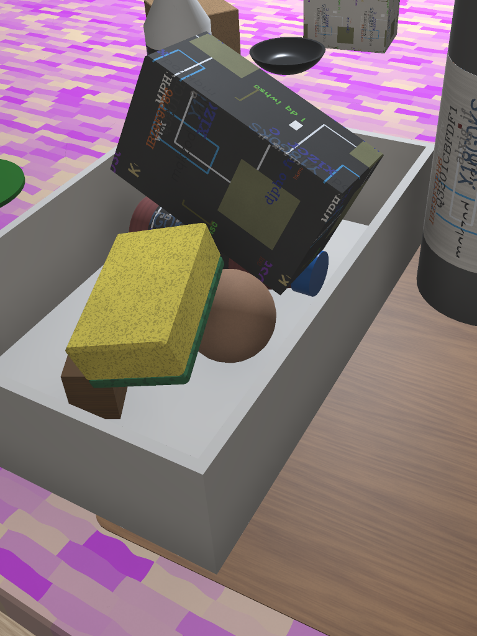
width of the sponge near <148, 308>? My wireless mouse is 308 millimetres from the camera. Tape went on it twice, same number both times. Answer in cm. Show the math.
Depth ≈ 37.7 cm
Opposite edges: (92, 288), (206, 322)
Size in the image = √((206 - 92)² + (322 - 288)²) = 119 px
Focal length ≈ 710 px
True size = depth × size in the image / focal length = 37.7 × 119 / 710 = 6.3 cm
